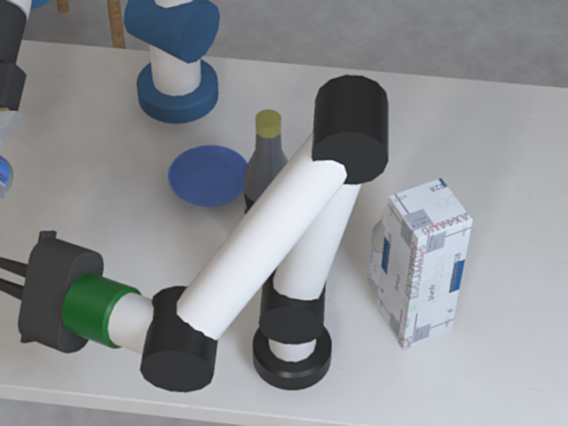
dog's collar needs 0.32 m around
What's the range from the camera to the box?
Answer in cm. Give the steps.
Physical size ≈ 9.6 cm
Opposite edges: (381, 259), (462, 268)
Apparent size = √((462 - 381)² + (268 - 259)²) = 81 px
Focal length ≈ 1190 px
Depth = focal length × physical size / apparent size = 1190 × 9.6 / 81 = 141.0 cm
